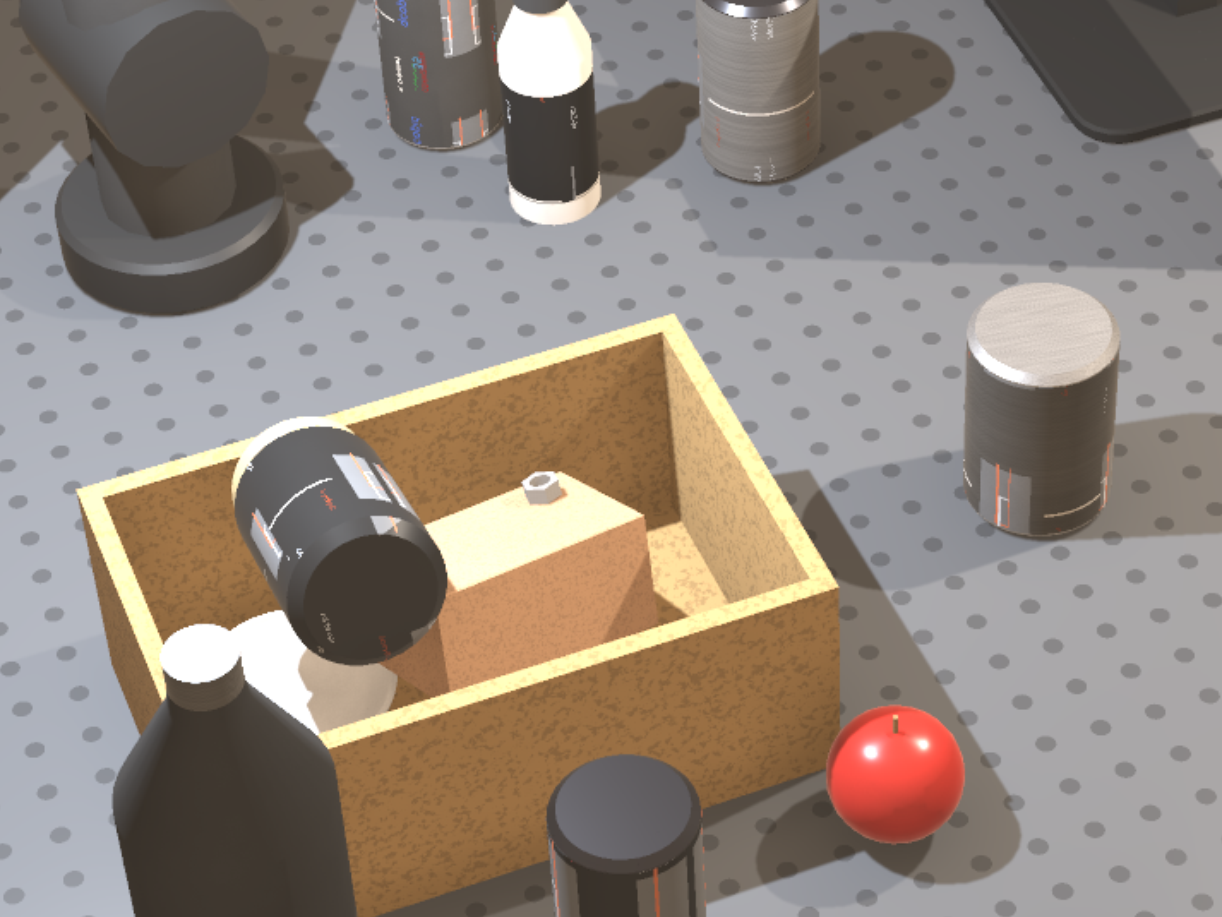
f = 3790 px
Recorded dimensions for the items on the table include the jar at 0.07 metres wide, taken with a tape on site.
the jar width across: 0.07 metres
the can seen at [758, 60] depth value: 2 metres
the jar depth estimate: 1.63 metres
